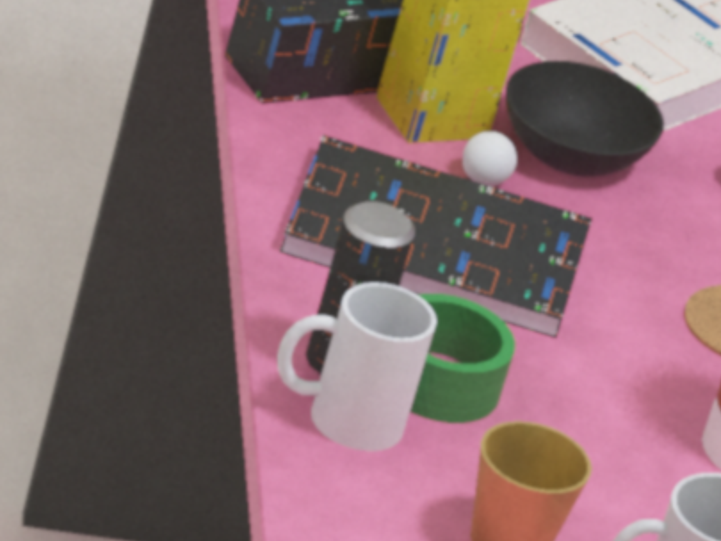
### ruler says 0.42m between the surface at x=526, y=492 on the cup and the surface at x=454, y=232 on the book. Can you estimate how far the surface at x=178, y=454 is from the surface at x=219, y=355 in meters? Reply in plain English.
I get 0.12m.

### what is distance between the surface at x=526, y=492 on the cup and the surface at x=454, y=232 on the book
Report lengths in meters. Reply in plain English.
I get 0.42m.

